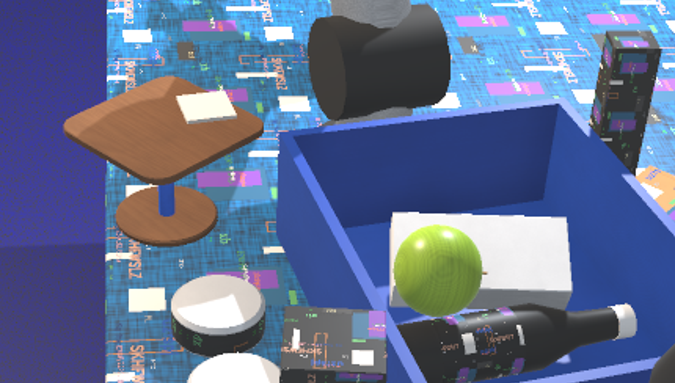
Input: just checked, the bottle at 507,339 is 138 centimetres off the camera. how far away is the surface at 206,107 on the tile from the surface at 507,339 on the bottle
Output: 46.2 centimetres
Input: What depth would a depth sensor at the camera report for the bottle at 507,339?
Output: 138 centimetres
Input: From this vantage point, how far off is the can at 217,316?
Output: 142.4 centimetres
